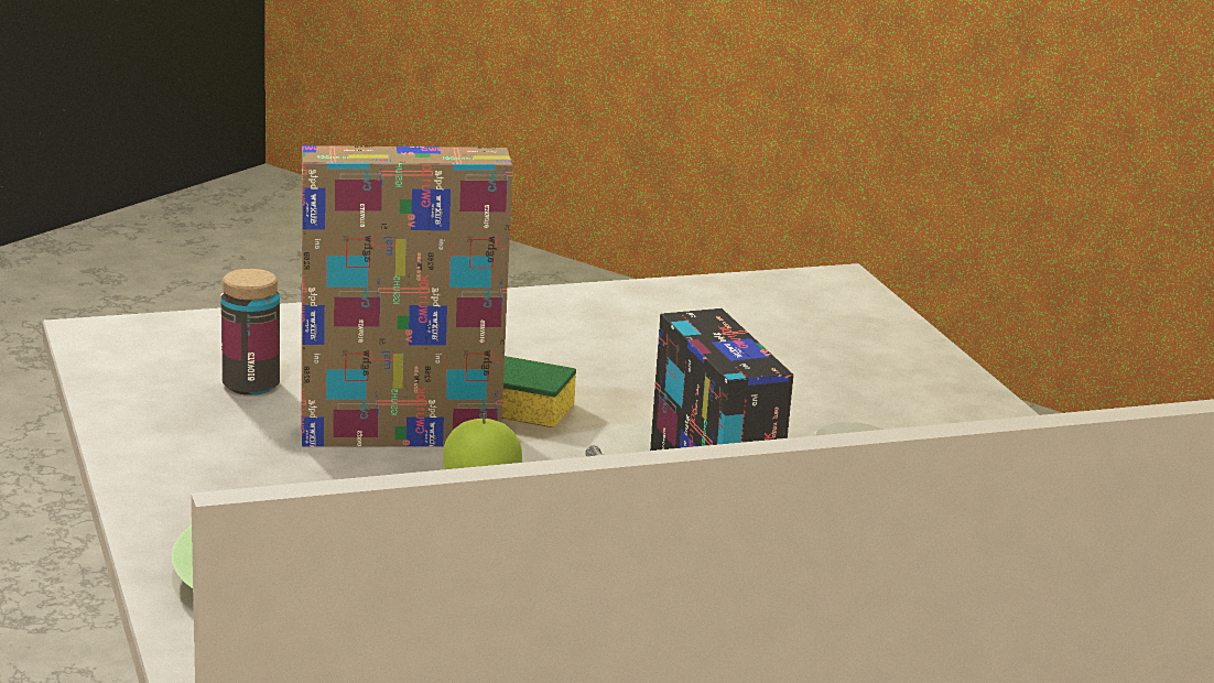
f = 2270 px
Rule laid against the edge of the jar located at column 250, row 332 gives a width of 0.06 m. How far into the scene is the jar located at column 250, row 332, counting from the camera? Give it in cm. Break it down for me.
True size ≈ 6.0 cm (your figure)
Endpoints: (221, 332), (279, 332)
Apparent size = 279 - 221 = 58 px
Depth = focal length * true size / apparent size = 2270 * 6.0 / 58 = 234.8 cm
